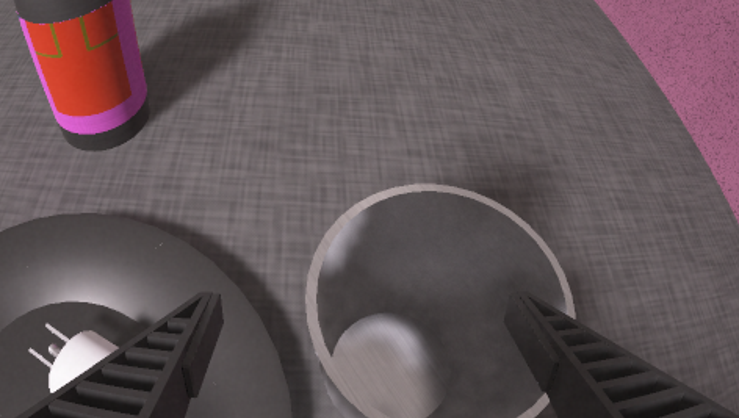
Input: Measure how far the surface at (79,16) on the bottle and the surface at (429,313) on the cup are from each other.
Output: 20.9 centimetres
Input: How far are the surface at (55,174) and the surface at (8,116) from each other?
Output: 7.3 centimetres
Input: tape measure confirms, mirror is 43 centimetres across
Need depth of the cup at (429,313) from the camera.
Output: 20.3 centimetres
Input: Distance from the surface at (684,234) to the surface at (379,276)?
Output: 24.3 centimetres
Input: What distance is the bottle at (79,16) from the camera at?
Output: 16.4 centimetres
